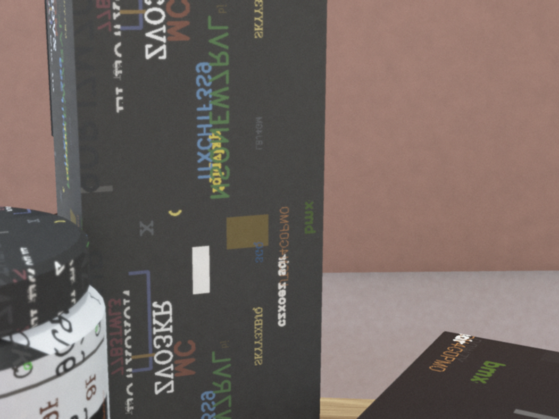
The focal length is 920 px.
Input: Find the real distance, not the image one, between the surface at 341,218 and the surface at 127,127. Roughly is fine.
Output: ~252 cm.
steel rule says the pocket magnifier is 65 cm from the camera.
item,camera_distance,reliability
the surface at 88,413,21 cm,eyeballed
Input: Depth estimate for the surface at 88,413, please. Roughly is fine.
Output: ~22 cm.
